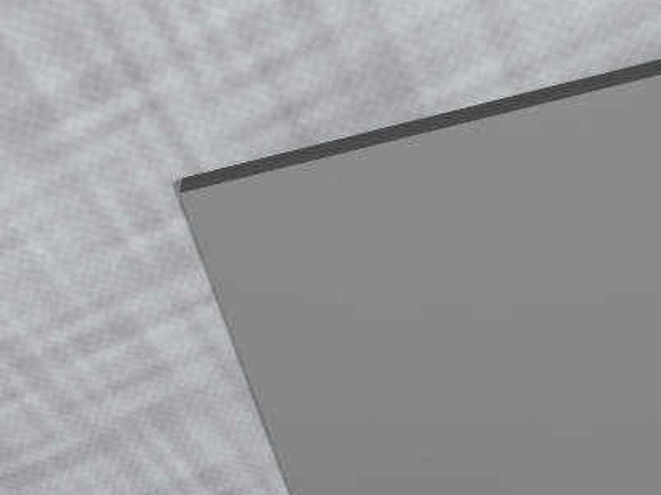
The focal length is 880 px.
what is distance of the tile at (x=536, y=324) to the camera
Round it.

About 10 cm.

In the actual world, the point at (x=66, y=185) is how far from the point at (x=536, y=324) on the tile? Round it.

About 5 cm.

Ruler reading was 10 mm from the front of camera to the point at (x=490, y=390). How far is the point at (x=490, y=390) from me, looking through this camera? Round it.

That 10 mm doesn't fit this picture. I'd estimate 10 cm.

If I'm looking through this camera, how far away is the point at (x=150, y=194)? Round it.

About 9 cm.

